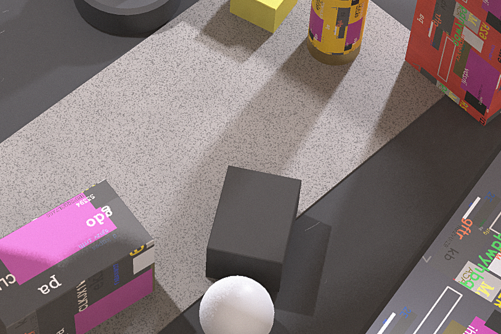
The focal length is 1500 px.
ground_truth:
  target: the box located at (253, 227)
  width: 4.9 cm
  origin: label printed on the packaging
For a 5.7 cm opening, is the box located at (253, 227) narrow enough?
Yes
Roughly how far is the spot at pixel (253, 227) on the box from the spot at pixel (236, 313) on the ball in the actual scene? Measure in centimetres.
6.4 cm
